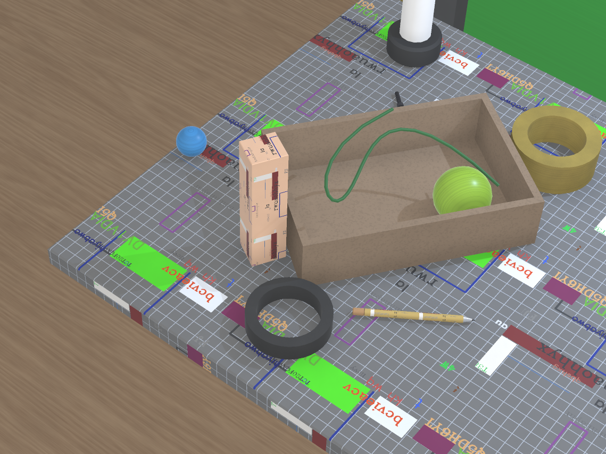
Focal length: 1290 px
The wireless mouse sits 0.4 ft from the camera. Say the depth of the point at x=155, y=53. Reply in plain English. The point at x=155, y=53 sits 10.4 ft from the camera.
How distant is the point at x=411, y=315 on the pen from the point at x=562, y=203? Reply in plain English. The point at x=411, y=315 on the pen and the point at x=562, y=203 are 0.9 ft apart.
